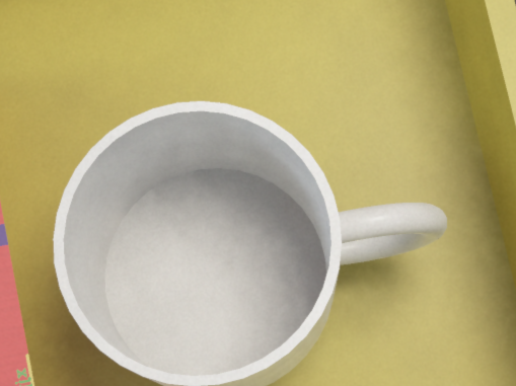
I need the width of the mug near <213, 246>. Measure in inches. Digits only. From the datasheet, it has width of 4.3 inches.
4.3

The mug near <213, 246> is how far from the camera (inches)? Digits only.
24.8

